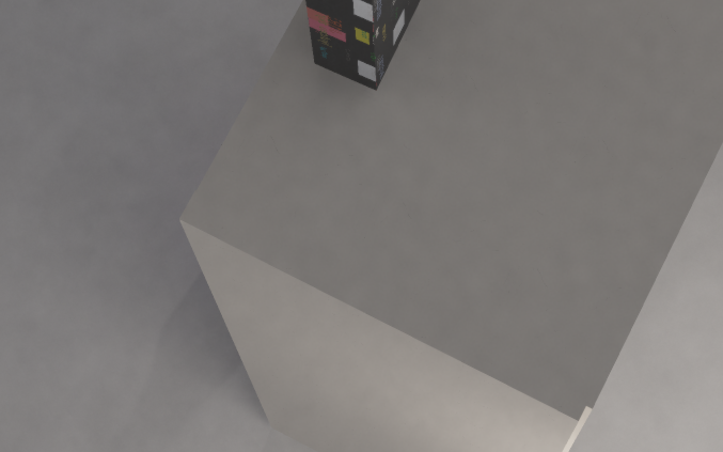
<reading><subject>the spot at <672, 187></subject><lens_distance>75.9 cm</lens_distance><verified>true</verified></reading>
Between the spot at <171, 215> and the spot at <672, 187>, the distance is 60.5 cm.
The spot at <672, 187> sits 75.9 cm from the camera.
